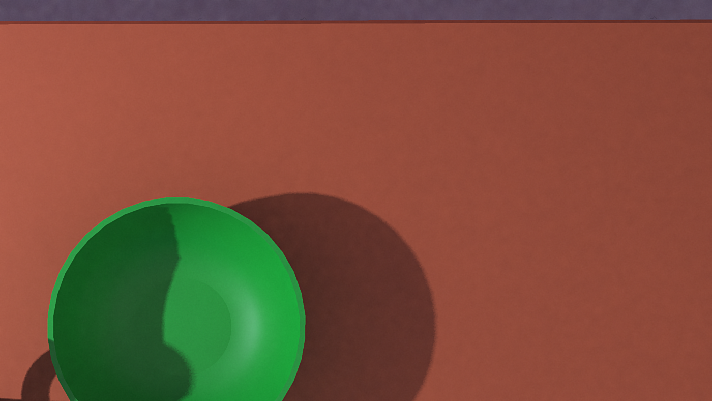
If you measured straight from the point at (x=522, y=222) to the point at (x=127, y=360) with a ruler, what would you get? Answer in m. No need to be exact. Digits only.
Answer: 0.2
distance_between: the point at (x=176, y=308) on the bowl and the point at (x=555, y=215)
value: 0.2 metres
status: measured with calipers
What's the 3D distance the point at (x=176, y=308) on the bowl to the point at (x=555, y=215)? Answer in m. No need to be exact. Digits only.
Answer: 0.2
